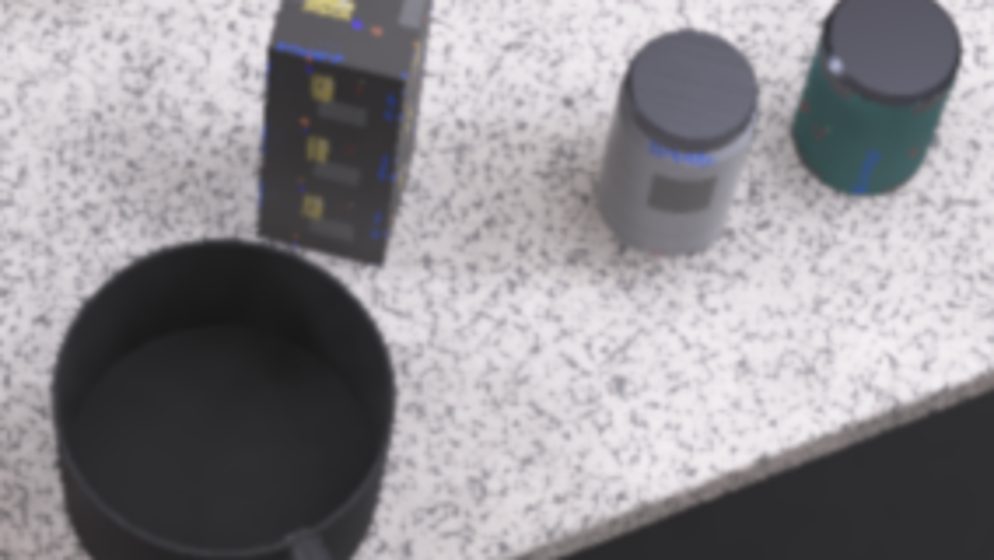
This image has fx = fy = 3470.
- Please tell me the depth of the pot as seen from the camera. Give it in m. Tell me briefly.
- 1.79 meters from the camera.
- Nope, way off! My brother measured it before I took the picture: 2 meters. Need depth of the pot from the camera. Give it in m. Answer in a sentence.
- No need to estimate: it's 2 meters.
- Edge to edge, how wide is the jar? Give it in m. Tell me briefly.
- 0.08 meters wide.
